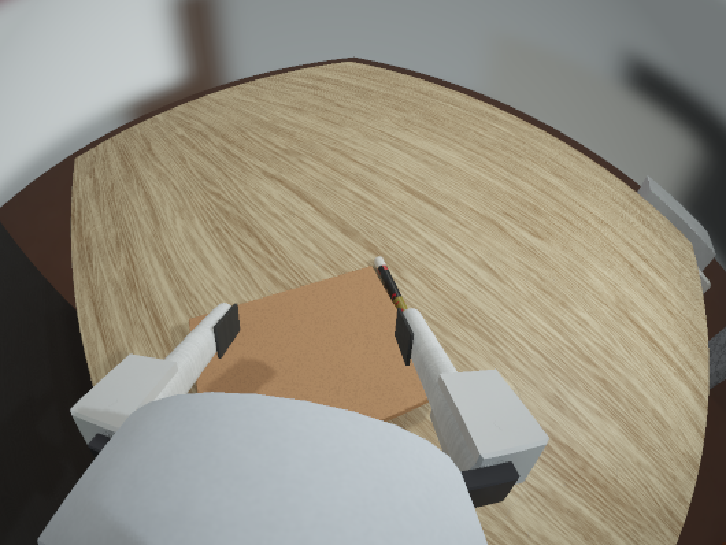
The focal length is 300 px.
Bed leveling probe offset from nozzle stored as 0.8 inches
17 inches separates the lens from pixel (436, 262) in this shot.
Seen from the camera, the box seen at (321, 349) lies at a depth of 11.7 inches.
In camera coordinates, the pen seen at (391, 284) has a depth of 15.1 inches.
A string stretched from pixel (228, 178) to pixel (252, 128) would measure 10.4 inches.
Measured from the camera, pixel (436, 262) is 17 inches away.
